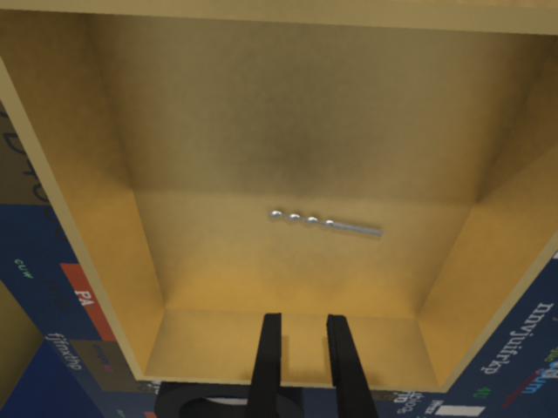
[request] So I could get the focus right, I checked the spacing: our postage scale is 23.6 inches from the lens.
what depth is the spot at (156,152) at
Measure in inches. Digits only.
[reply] 5.4
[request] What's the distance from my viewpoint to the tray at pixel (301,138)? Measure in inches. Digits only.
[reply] 5.2
